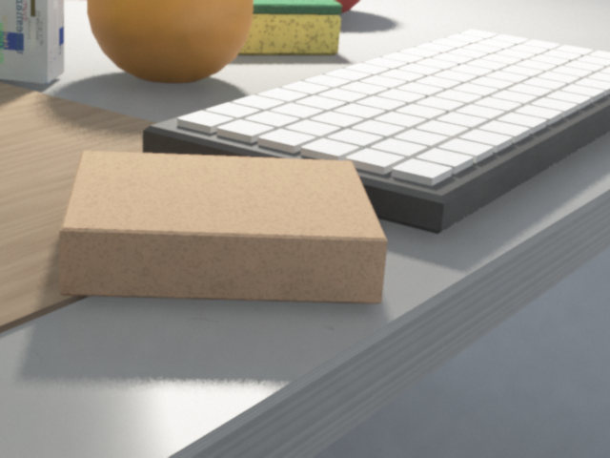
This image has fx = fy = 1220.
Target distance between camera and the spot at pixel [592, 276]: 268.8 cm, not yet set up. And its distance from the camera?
228 cm
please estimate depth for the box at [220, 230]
35.1 cm
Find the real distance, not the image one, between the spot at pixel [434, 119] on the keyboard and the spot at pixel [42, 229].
18.4 cm
